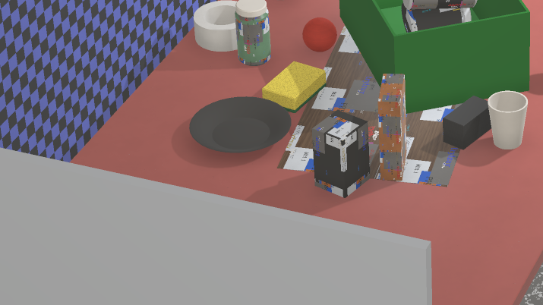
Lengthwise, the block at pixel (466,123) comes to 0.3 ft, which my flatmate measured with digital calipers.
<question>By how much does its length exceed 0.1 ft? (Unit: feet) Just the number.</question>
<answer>0.2</answer>
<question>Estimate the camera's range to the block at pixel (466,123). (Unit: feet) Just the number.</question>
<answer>11.3</answer>
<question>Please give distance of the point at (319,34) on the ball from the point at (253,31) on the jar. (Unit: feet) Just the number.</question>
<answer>0.4</answer>
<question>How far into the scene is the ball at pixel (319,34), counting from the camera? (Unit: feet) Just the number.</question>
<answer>12.2</answer>
